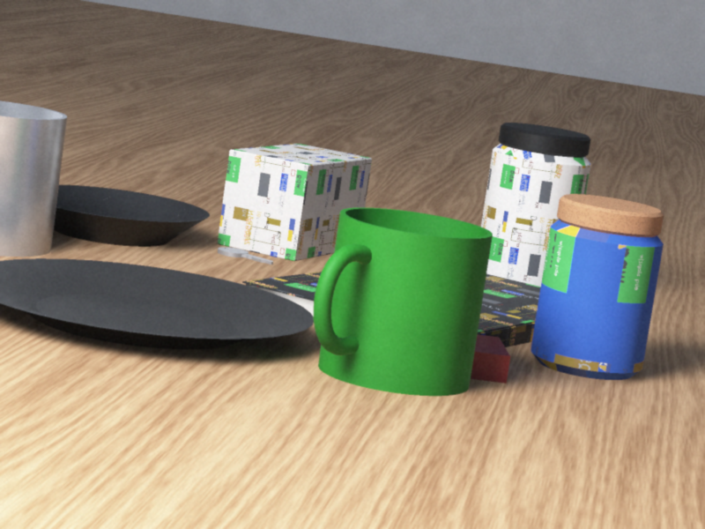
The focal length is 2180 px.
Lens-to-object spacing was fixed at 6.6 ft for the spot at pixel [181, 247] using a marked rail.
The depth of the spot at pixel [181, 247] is 6.6 ft.
